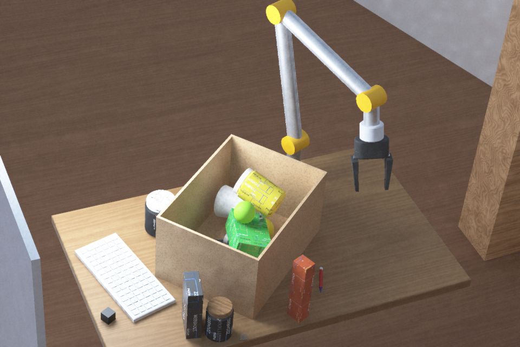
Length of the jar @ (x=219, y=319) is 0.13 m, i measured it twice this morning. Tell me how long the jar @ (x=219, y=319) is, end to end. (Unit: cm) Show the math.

True span ≈ 13.0 cm (given)
Answer: 13.0 cm
